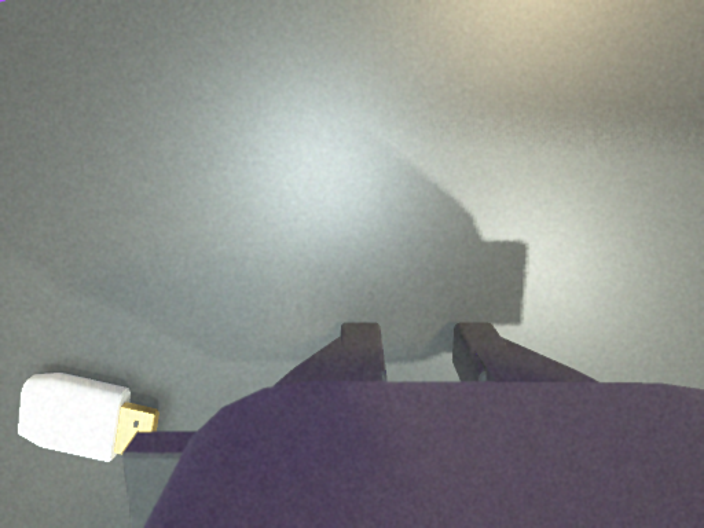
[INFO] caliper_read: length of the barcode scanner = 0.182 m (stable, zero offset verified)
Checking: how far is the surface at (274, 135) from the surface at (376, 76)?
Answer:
0.027 m
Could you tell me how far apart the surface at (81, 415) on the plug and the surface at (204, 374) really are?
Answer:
0.032 m
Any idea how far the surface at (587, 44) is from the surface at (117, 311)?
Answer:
0.131 m
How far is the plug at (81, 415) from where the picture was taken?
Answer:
0.127 m
